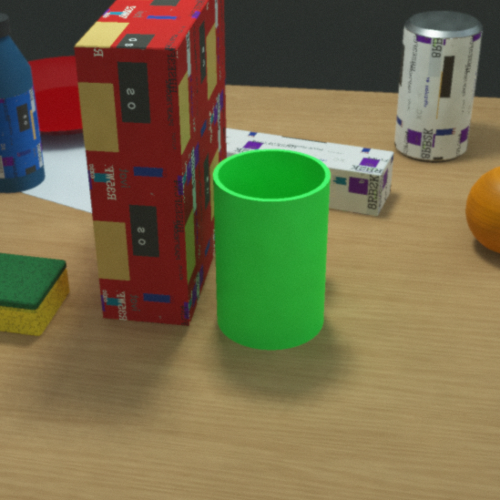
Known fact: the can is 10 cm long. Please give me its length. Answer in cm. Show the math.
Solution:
Physical size ~ 10.0 cm (as stated)
Answer: 10.0 cm
